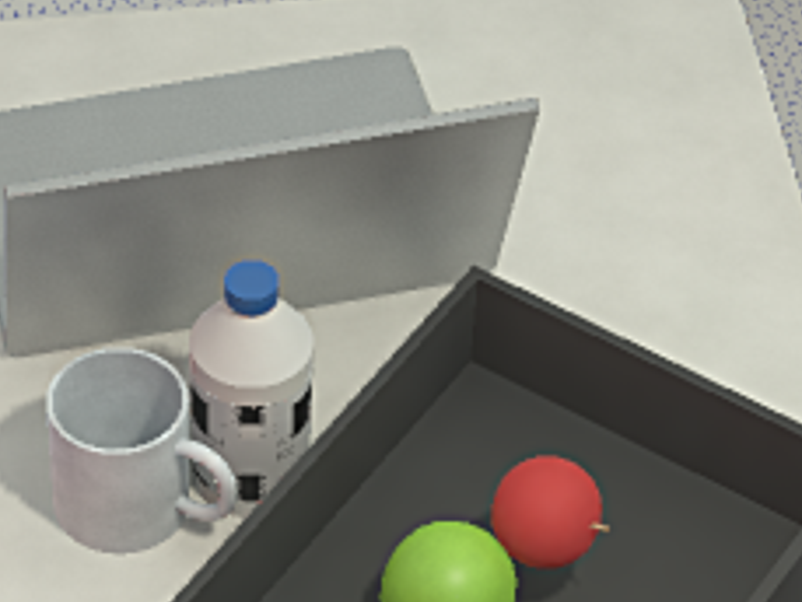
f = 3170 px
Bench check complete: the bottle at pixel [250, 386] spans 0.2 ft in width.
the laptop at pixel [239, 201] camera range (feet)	5.4
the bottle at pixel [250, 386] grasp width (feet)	0.2
